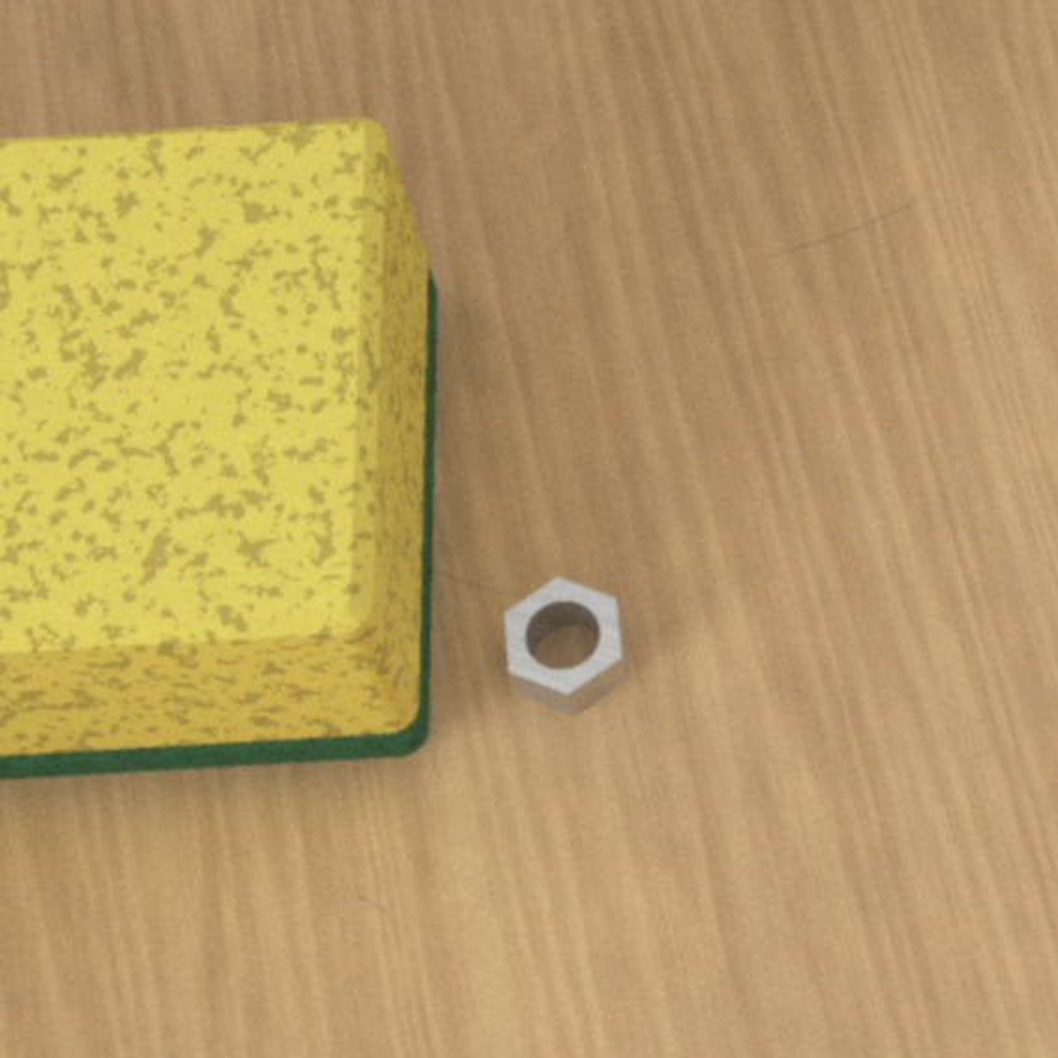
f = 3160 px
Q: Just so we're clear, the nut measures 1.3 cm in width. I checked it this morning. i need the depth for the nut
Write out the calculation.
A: Actual size: about 1.3 cm (your figure)
Opposite edges: (509, 651), (624, 642)
Size in the image = sqrt((624 - 509)^2 + (651 - 642)^2) = 115 px
Distance from the camera = focal length * actual size / size in the image = 3160 * 1.3 / 115 = 35.7 cm
